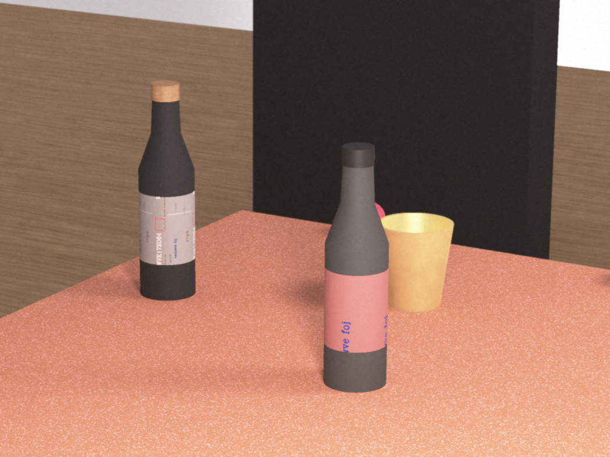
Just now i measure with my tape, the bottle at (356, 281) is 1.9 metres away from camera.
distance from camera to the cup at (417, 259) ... 2.1 metres.
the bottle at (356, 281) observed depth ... 1.9 metres.
